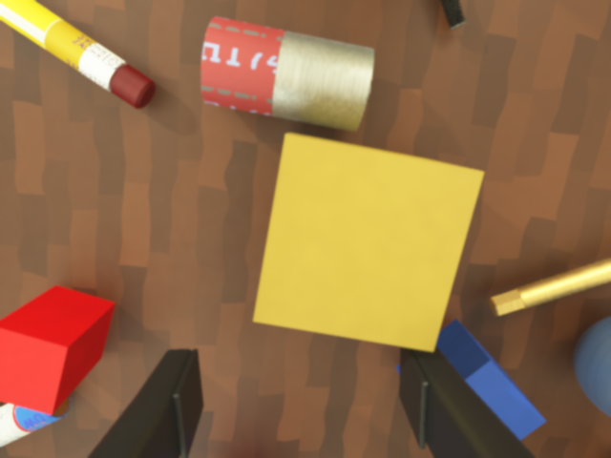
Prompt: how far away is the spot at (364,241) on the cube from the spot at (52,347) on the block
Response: 103 mm

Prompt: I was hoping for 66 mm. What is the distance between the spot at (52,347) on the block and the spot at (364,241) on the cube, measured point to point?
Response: 103 mm

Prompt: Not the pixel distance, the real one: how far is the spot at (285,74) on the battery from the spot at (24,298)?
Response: 134 mm

